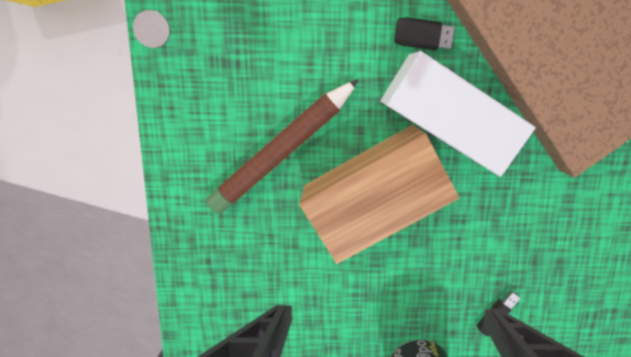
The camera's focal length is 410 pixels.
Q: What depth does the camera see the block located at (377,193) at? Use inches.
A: 10.2 inches
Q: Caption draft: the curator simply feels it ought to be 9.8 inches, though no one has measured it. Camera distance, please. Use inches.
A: 10.2 inches
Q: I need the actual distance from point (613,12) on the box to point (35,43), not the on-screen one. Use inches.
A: 15.2 inches
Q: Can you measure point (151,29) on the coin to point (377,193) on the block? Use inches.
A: 7.5 inches
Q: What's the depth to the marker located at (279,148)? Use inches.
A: 11.3 inches
